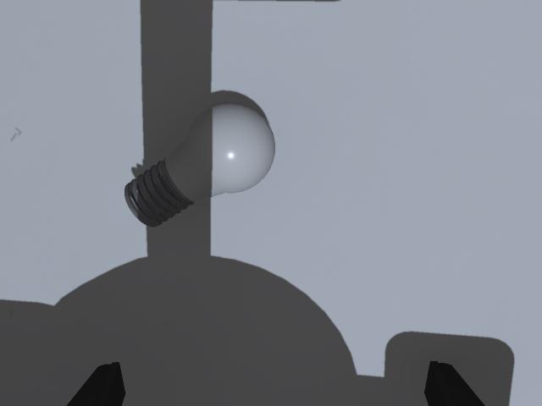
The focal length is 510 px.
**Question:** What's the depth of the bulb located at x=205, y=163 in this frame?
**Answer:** 10 centimetres

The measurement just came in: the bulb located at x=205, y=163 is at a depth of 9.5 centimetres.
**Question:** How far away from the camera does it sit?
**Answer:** 9.5 centimetres

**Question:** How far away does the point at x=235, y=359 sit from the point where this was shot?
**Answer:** 12.6 centimetres

